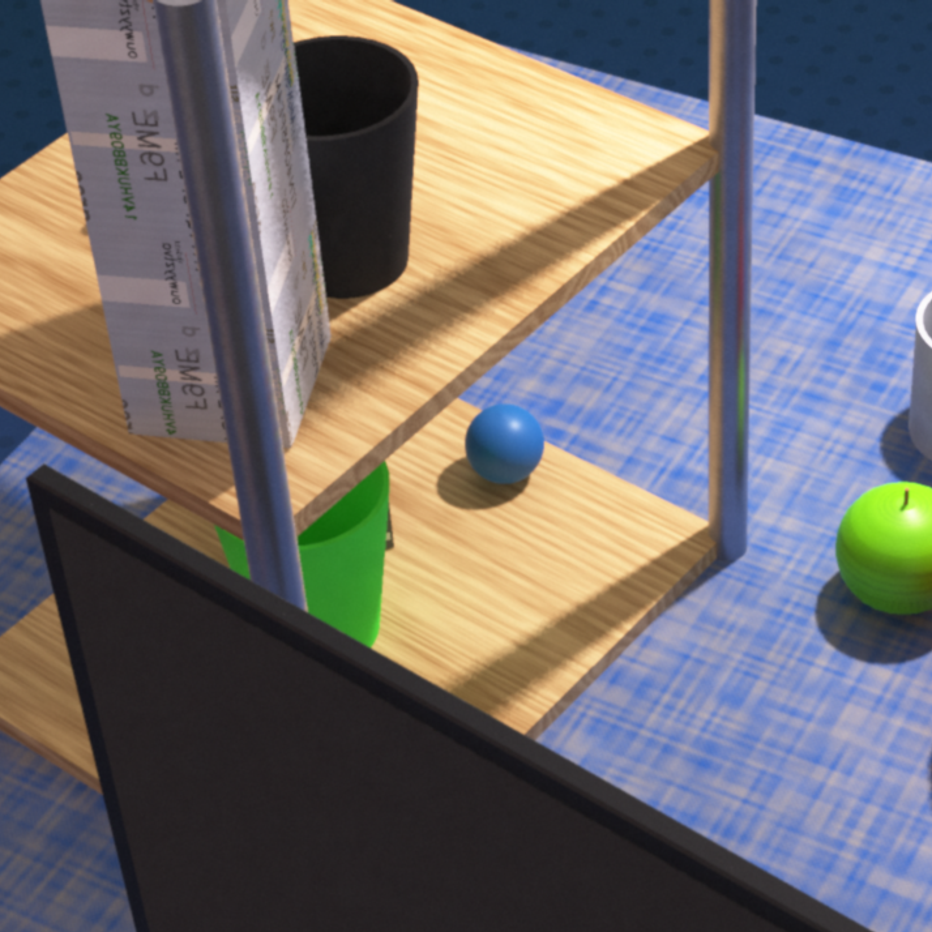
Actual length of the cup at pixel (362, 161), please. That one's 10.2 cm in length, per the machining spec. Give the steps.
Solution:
Real span ~ 10.2 cm, as given
Answer: 10.2 cm
